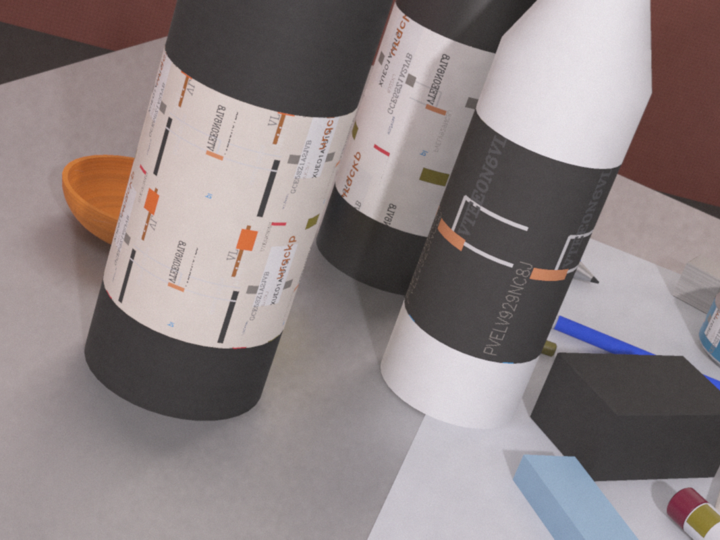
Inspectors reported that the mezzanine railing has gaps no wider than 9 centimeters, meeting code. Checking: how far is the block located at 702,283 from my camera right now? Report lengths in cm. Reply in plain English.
The distance between the lens and the block located at 702,283 is 95 centimeters.
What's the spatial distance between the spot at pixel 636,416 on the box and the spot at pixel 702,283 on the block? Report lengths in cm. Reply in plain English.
Measured in 3D, the distance from the spot at pixel 636,416 on the box to the spot at pixel 702,283 on the block is 28 centimeters.
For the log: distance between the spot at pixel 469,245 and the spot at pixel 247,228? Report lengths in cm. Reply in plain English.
In the real scene, the spot at pixel 469,245 and the spot at pixel 247,228 are separated by 13 centimeters, point to point.
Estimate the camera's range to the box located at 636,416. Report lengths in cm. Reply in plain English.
Measured from the camera, the box located at 636,416 is 70 centimeters away.
